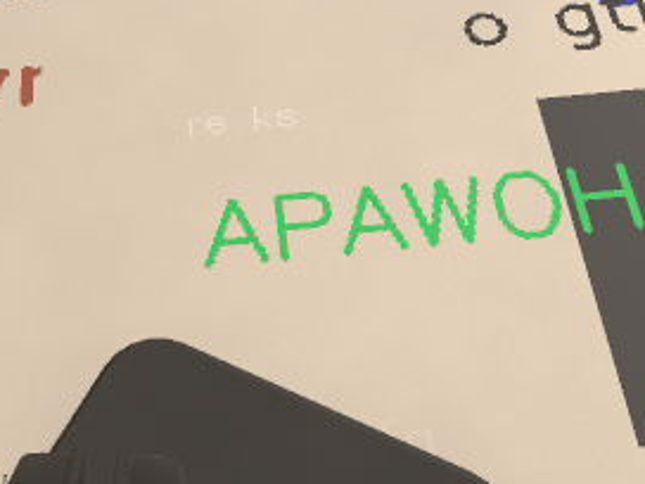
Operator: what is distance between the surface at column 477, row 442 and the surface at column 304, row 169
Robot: 64 millimetres.
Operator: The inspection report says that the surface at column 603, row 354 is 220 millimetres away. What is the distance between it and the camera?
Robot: 220 millimetres.
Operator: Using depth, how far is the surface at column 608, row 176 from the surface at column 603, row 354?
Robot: 39 millimetres.
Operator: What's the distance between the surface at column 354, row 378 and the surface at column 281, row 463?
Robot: 24 millimetres.
